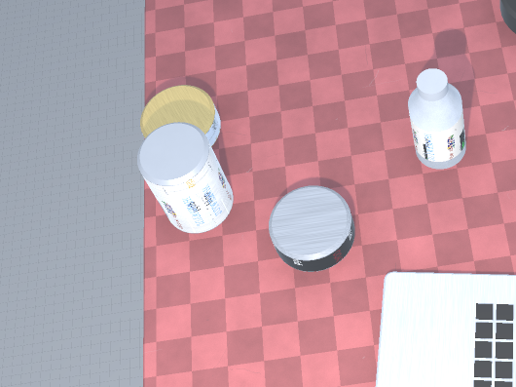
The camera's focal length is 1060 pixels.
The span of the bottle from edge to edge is 5cm.
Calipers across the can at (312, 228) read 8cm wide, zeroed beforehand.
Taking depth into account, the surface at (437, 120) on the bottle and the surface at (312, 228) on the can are 16cm apart.
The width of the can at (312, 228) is 8cm.
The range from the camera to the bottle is 101cm.
